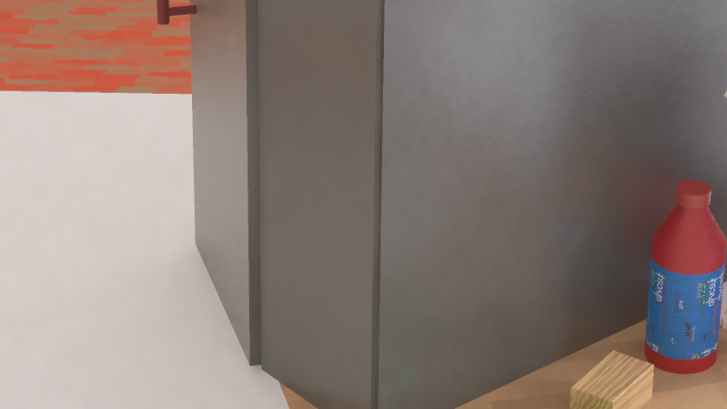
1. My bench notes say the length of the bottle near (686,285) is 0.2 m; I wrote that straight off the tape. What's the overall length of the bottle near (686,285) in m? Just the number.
0.2
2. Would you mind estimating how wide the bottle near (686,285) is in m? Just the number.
0.07
